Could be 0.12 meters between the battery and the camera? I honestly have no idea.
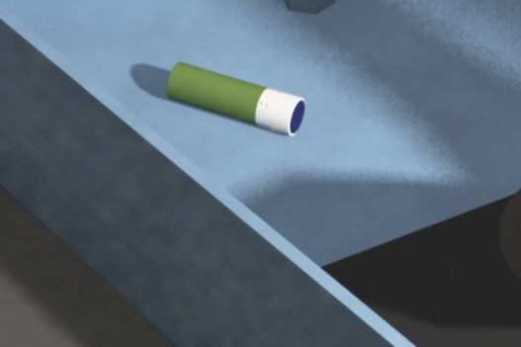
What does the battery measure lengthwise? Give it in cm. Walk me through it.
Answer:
Depth ≈ 80.3 cm
Edges: (168, 78), (301, 118)
Apparent size = sqrt((301 - 168)^2 + (118 - 78)^2) = 139 px
Focal length ≈ 2210 px
Actual size = depth * apparent size / focal length = 80.3 * 139 / 2210 = 5.1 cm
